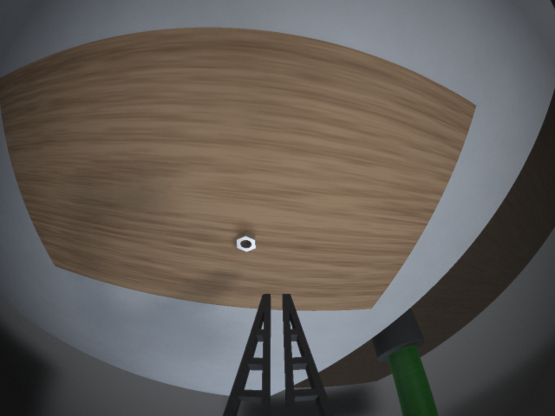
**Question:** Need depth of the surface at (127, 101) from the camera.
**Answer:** 105 millimeters.

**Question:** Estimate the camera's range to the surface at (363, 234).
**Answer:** 167 millimeters.

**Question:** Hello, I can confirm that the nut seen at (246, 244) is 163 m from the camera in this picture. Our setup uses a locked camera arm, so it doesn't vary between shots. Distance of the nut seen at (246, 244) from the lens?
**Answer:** 163 m can't be right. It looks like about 163 millimeters.

